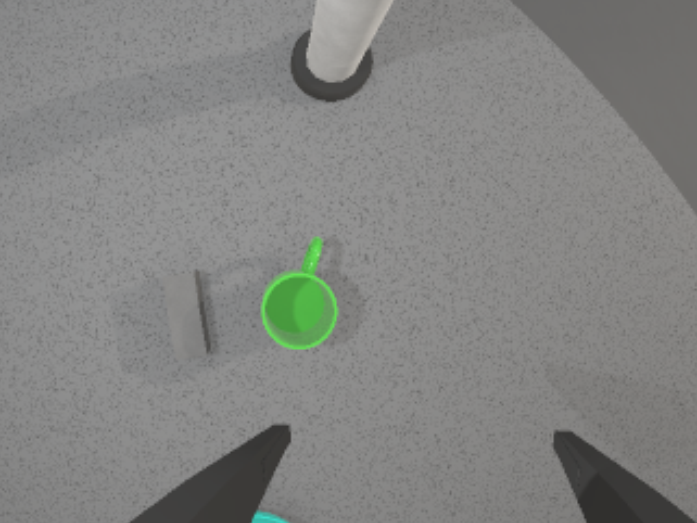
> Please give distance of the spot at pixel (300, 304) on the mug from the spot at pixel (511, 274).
approx 0.253 metres
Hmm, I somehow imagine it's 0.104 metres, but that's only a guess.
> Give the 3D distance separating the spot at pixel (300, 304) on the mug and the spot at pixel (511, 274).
I get 0.253 metres.
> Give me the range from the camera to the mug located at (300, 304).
It's about 0.499 metres away.
